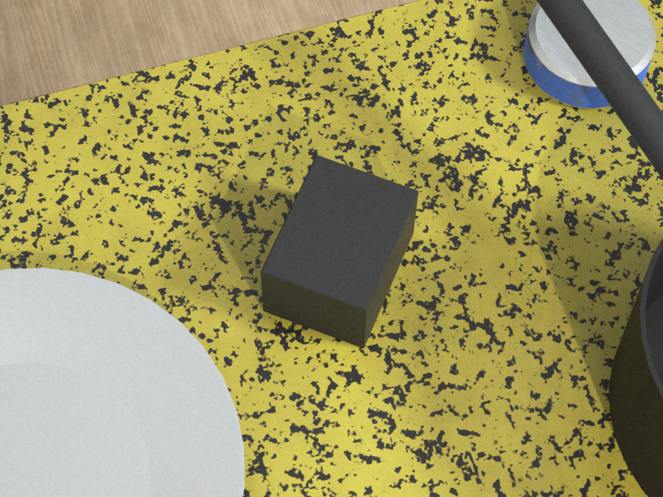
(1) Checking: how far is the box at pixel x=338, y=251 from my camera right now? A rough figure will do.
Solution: 91cm
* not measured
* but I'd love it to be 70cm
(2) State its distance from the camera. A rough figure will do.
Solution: 91cm
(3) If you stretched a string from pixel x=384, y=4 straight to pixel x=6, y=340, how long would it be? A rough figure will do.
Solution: 118cm
